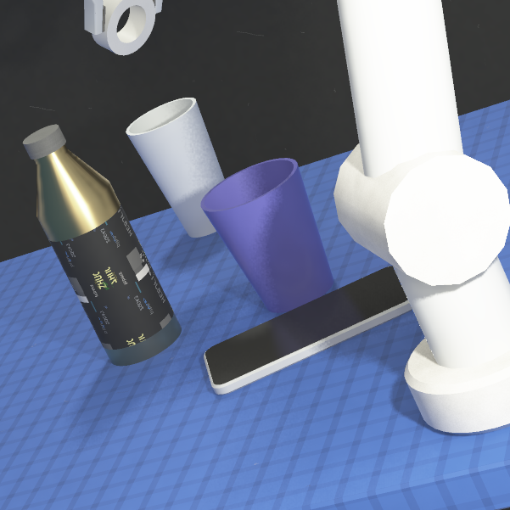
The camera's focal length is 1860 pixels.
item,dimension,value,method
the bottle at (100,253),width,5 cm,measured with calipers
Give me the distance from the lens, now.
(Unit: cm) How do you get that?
Actual size = 5.0 cm (your figure)
Edge pixels: (60, 261), (131, 225)
Size in pixels = √((131 - 60)² + (261 - 225)²) = 80 px
Distance from the camera = focal length · actual size / size in pixels = 1860 · 5.0 / 80 = 116.2 cm
